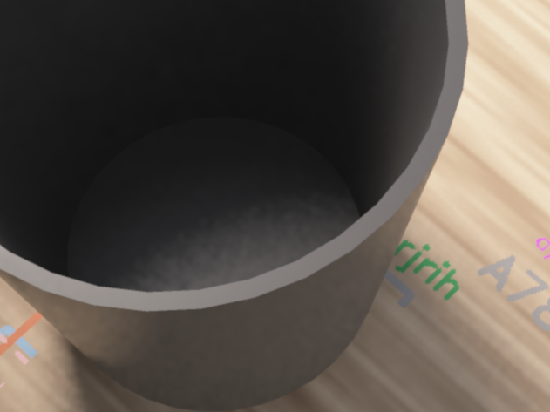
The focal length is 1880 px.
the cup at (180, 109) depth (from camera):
14.8in
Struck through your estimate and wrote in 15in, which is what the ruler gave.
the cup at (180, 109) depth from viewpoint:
15in
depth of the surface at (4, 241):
12.8in
